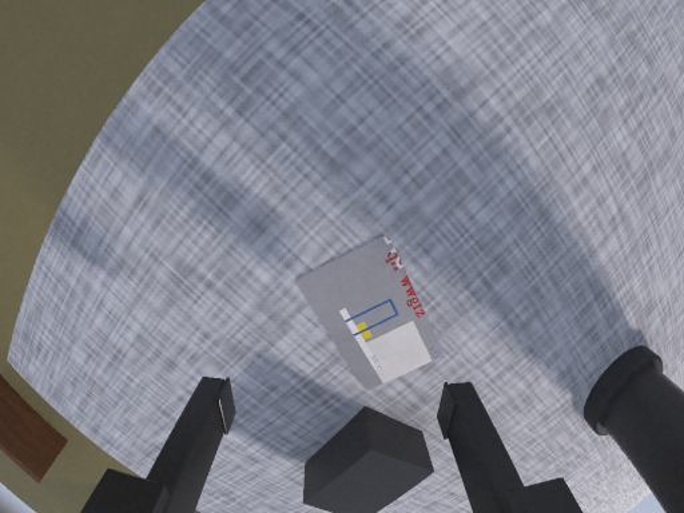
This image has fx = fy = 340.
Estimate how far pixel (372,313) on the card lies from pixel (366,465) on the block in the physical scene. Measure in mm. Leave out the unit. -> 93
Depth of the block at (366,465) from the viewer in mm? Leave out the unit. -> 177
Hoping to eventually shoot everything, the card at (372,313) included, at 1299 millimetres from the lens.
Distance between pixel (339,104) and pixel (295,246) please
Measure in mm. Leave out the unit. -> 74
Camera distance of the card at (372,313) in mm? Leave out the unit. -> 187
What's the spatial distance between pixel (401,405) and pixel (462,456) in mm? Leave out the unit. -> 97
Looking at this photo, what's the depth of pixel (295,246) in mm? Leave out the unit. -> 174
